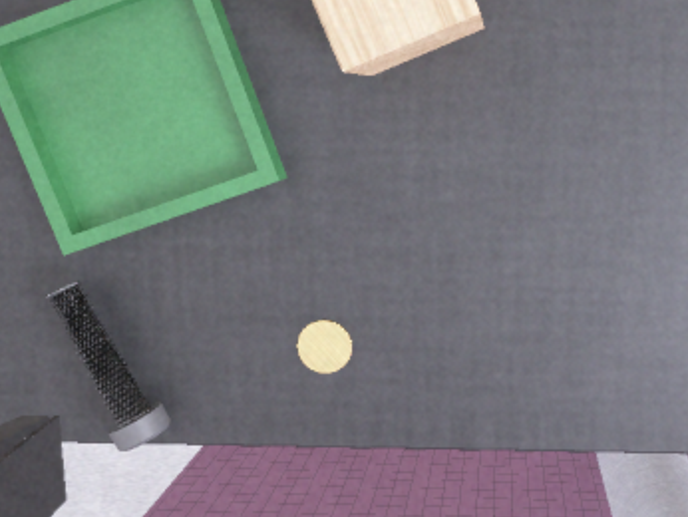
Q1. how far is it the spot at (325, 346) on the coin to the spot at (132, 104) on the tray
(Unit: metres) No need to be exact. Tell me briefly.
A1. About 0.14 m apart.

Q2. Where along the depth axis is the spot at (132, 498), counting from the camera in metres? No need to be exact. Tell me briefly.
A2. About 1.32 m from the camera.

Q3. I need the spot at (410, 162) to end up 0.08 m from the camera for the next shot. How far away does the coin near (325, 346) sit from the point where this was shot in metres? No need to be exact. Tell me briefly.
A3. 0.37 m.

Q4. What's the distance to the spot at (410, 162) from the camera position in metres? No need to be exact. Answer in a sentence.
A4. The camera is 0.34 m from the spot at (410, 162).

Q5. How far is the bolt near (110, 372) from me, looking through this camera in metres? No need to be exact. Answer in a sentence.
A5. That's 0.37 m.

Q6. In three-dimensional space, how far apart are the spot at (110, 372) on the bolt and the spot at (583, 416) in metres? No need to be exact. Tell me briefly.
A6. Roughly 0.21 m.

